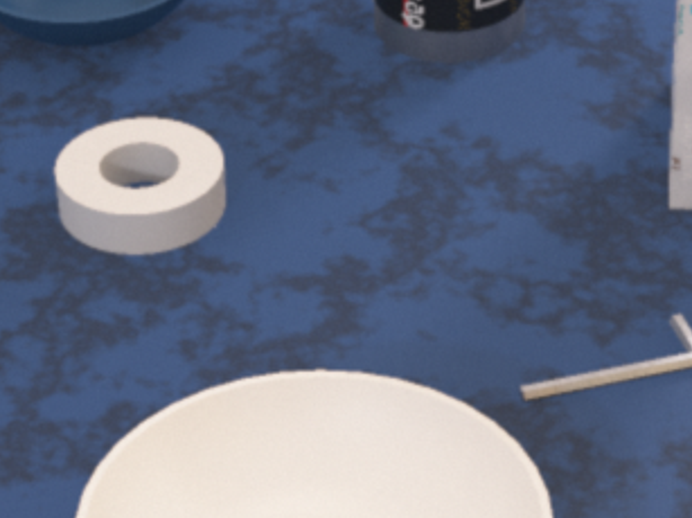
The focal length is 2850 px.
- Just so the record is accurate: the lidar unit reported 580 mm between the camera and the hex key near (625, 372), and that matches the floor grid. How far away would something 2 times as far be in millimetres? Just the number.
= 1160
